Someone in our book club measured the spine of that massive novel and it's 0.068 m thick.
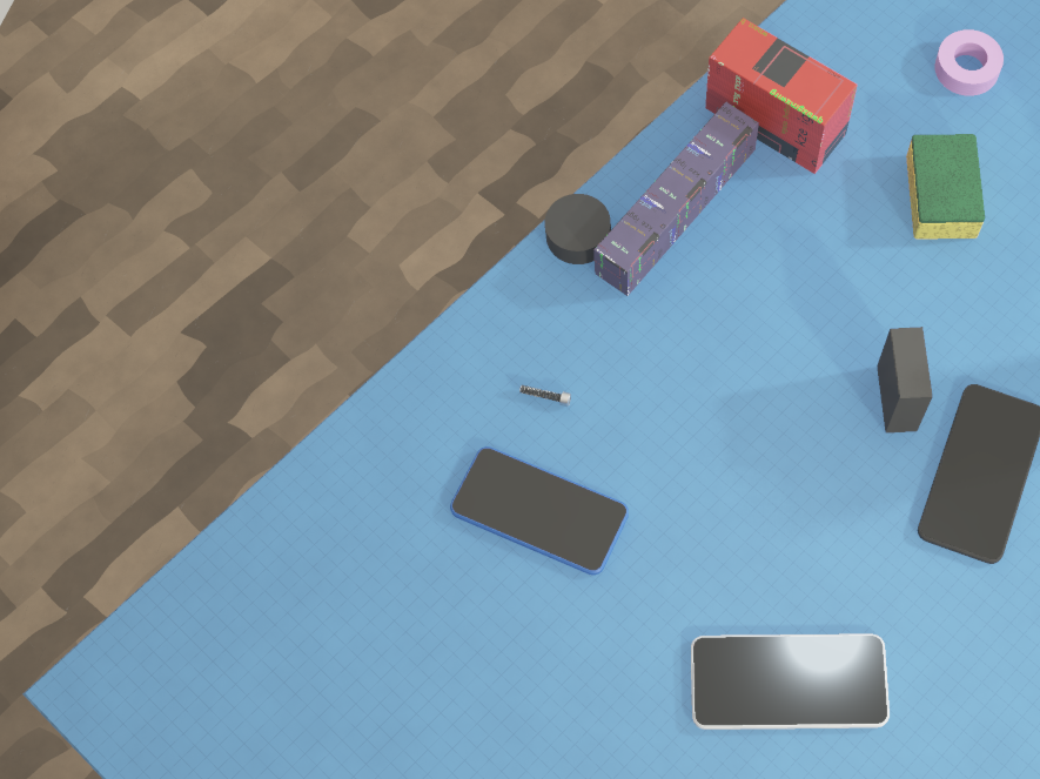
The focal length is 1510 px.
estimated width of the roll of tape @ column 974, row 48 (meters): 0.06
